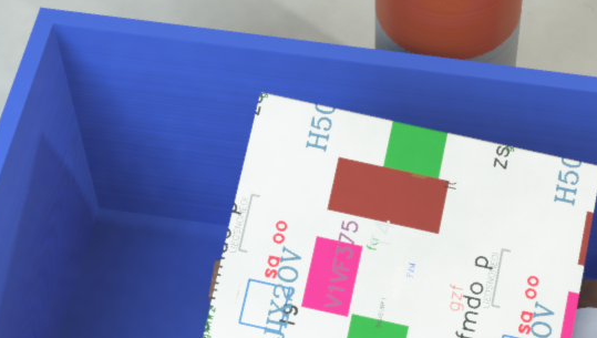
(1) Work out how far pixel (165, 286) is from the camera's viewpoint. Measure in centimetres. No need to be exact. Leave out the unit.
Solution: 96
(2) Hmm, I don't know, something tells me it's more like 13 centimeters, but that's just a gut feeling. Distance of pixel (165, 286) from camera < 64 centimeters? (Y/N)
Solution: N.
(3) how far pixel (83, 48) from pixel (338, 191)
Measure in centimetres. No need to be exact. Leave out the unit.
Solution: 19
